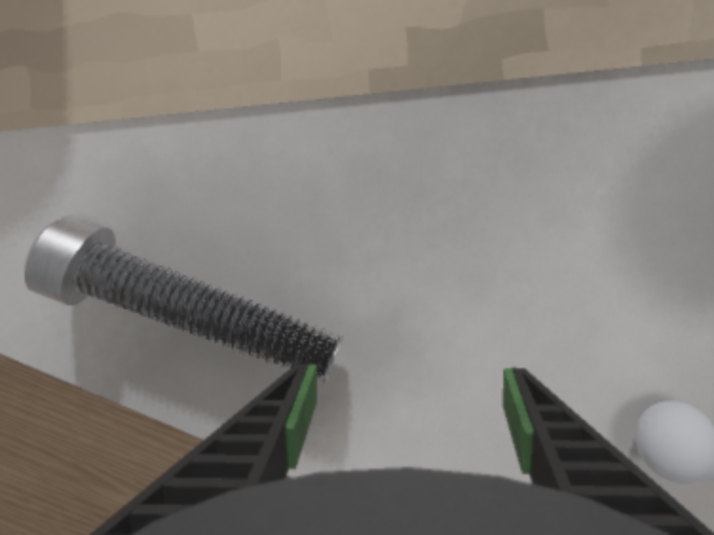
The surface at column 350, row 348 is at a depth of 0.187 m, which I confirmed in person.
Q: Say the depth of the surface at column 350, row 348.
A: 0.187 m.
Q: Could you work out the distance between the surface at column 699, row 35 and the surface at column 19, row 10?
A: ~0.197 m.
